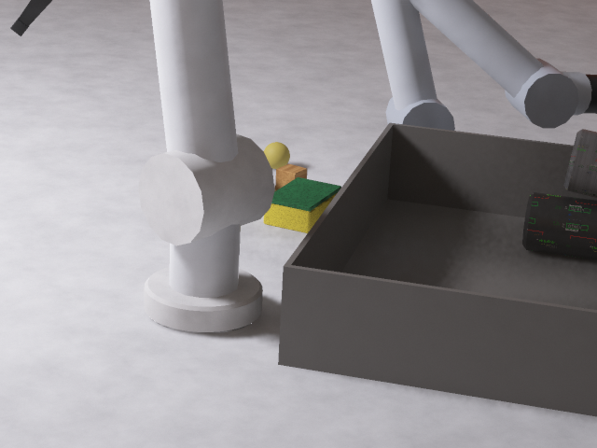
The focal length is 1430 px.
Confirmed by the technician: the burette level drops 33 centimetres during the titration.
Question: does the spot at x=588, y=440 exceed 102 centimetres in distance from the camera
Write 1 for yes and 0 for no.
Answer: 1

